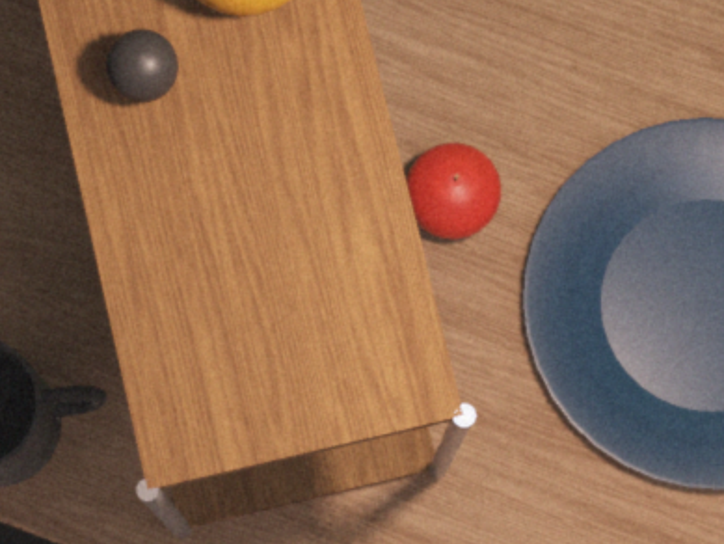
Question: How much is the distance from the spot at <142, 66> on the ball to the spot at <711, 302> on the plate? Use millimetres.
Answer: Looks like 474 mm.

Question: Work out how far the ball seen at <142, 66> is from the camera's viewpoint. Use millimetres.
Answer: Somewhere near 1111 mm.

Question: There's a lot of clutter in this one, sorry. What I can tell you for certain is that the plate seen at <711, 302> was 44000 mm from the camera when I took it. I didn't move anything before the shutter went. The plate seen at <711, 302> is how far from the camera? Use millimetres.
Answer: It looks closer to 1402 mm, so I'd double-check that 44000 mm.

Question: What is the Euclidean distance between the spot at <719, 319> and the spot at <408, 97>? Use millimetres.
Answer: Approximately 258 mm.

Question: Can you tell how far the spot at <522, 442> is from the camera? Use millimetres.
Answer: About 1385 mm from the camera.

